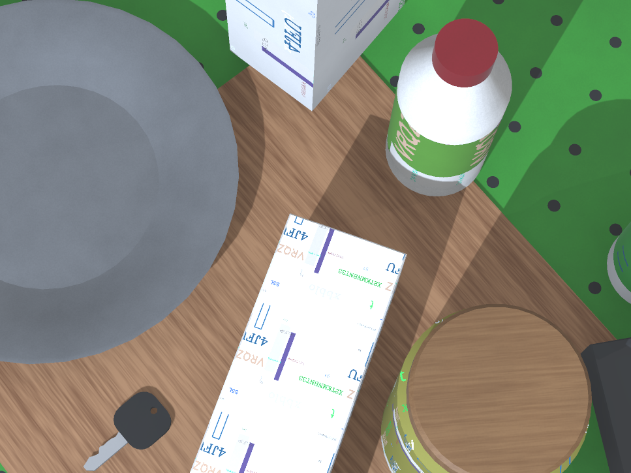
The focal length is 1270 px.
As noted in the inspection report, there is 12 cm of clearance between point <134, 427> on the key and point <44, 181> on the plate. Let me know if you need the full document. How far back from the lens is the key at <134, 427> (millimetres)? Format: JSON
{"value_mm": 542}
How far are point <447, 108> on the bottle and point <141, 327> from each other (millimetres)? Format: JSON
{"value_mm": 159}
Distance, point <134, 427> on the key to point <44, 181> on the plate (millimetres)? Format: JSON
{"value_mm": 120}
